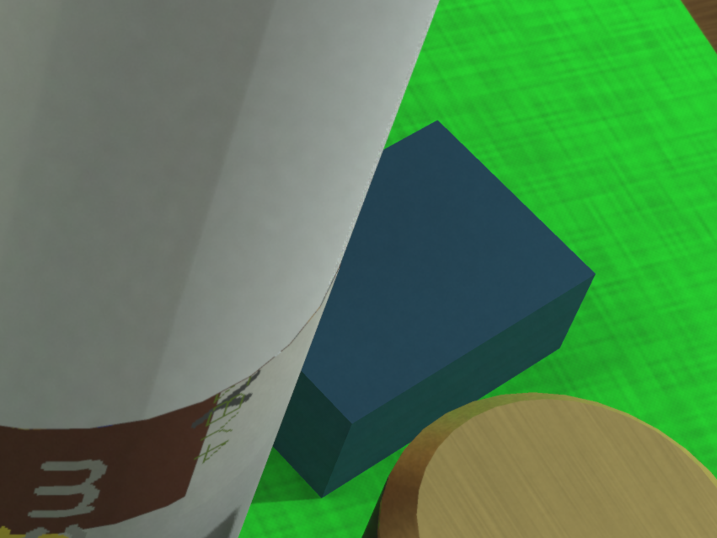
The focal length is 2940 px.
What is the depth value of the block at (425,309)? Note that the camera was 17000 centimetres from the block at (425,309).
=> It looks closer to 55.2 centimetres, so I'd double-check that 17000 centimetres.
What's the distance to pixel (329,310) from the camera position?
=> That's 54.6 centimetres.
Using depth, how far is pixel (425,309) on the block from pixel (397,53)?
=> Around 22.6 centimetres.
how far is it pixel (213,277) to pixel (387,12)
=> It comes to 4 centimetres.
